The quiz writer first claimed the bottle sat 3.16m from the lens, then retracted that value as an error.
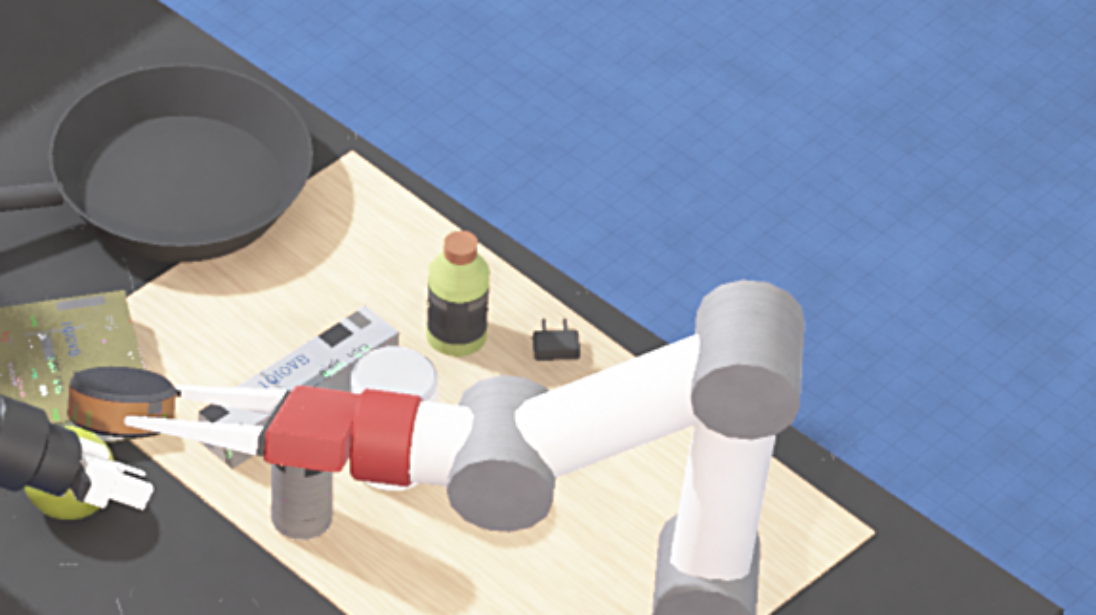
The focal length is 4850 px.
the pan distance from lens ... 4.46m
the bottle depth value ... 4.24m
